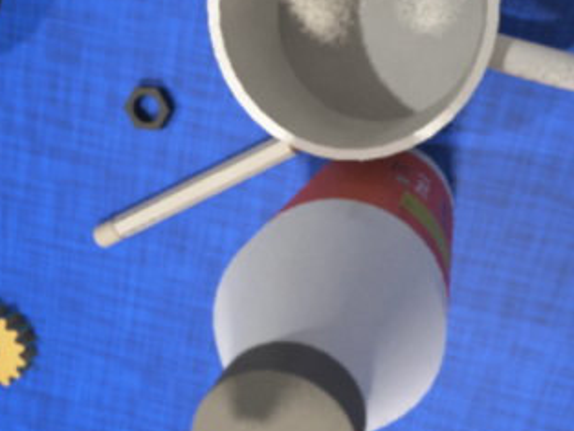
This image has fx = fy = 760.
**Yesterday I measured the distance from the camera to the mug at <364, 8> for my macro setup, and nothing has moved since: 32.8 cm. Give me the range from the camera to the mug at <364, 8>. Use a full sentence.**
The mug at <364, 8> is at a depth of 32.8 cm.

